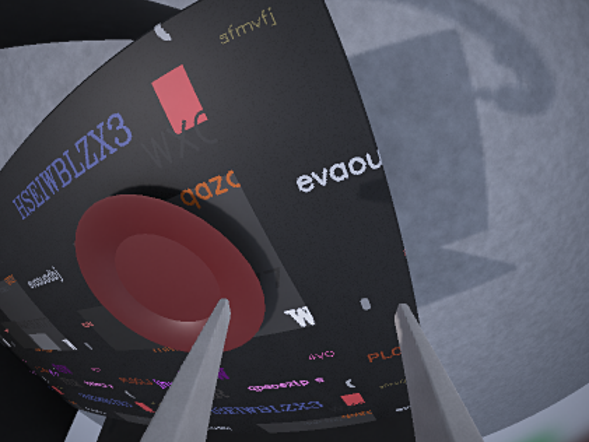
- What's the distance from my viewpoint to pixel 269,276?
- Estimated at 230 mm.
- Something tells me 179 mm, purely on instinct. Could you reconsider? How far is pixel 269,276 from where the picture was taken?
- 230 mm from the camera.
